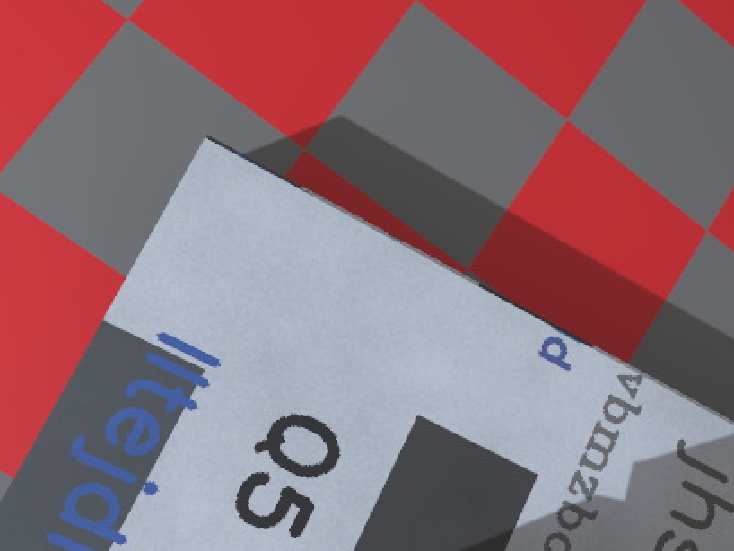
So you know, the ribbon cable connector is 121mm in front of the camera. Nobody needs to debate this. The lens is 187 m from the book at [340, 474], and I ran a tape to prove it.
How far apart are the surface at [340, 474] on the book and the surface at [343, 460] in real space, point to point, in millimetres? 3mm
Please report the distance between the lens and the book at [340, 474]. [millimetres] It looks closer to 187mm, so I'd double-check that 187 m.
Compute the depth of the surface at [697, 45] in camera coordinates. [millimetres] 247mm
